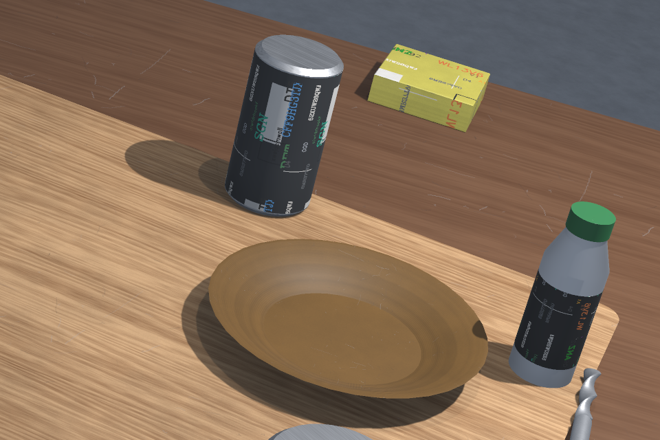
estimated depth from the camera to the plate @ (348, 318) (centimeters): 114.3
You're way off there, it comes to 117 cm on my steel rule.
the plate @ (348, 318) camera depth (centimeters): 117
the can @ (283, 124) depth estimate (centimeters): 124.3
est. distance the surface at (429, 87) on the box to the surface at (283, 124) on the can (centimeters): 29.5
